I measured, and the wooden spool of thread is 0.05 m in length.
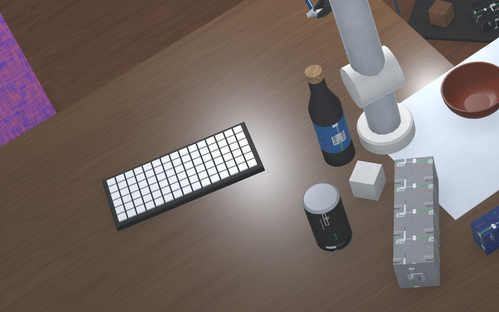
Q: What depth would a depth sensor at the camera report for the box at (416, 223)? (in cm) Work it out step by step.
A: True size ≈ 23.5 cm
Endpoints: (414, 157), (416, 286)
Apparent size = √((416 - 414)² + (286 - 157)²) = 129 px
Focal length ≈ 1260 px
Distance = focal length · true size / apparent size = 1260 · 23.5 / 129 = 229.5 cm
